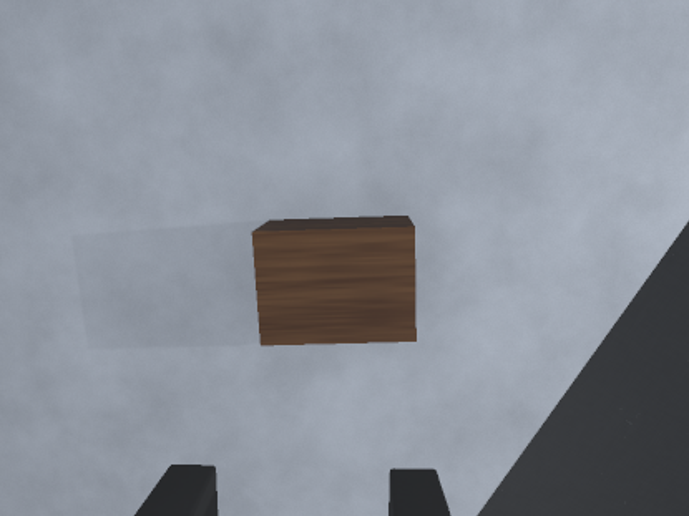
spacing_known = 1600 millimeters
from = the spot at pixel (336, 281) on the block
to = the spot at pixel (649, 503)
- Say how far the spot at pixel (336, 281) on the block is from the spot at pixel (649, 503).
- I get 1600 millimeters.
